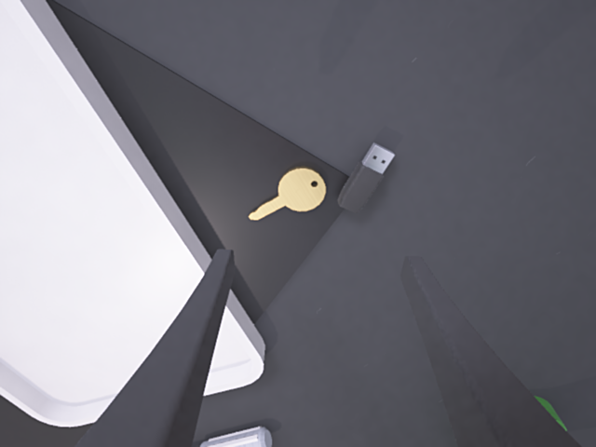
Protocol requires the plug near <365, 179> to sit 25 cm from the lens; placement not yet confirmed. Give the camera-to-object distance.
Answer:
17.9 cm.
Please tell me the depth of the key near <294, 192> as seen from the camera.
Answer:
18.9 cm.
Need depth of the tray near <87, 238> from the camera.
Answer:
20.5 cm.
